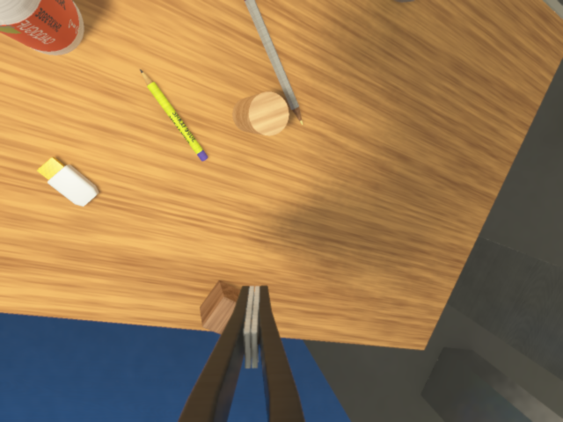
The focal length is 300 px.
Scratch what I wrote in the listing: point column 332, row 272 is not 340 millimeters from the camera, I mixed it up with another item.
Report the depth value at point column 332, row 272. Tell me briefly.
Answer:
I'd estimate 406 millimeters.
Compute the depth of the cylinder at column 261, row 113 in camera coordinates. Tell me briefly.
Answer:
247 millimeters, roughly.
